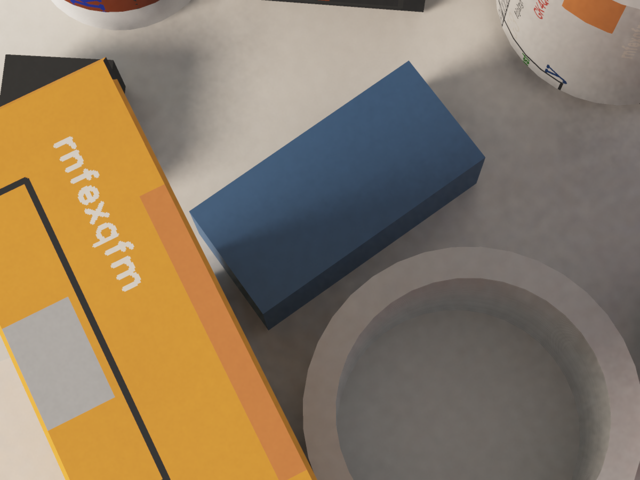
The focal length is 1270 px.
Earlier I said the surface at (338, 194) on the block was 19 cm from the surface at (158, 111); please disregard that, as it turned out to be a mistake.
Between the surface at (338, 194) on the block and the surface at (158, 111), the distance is 7.6 cm.
